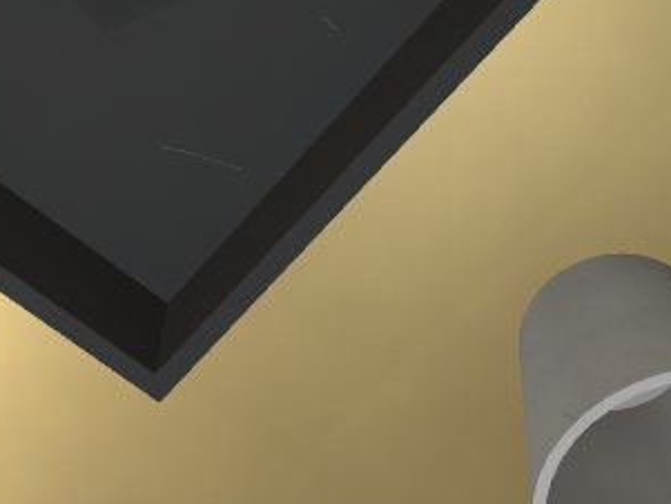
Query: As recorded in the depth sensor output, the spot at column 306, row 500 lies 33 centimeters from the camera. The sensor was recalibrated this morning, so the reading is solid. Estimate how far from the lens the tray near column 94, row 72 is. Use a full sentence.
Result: The tray near column 94, row 72 sits 27.1 centimeters from the camera.
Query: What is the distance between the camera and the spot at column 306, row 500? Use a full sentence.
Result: Seen from the camera, the spot at column 306, row 500 lies at a depth of 33 centimeters.
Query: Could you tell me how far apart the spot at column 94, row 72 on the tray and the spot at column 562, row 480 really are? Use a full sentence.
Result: From the spot at column 94, row 72 on the tray to the spot at column 562, row 480 it is 14.4 centimeters.
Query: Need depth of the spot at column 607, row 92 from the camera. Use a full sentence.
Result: In camera coordinates, the spot at column 607, row 92 has a depth of 28.2 centimeters.
